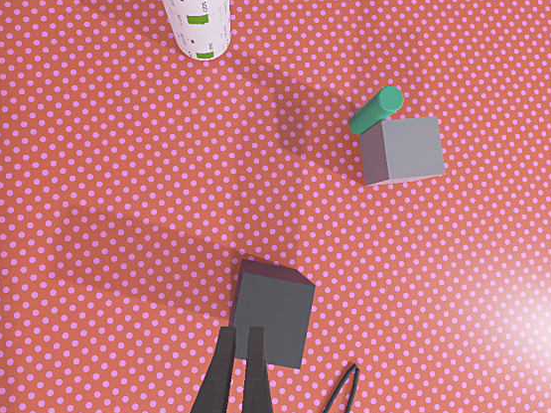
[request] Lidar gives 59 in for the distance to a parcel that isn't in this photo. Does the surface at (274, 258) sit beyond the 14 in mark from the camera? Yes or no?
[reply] No
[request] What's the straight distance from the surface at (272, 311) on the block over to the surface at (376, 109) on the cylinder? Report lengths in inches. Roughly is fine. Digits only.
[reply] 7
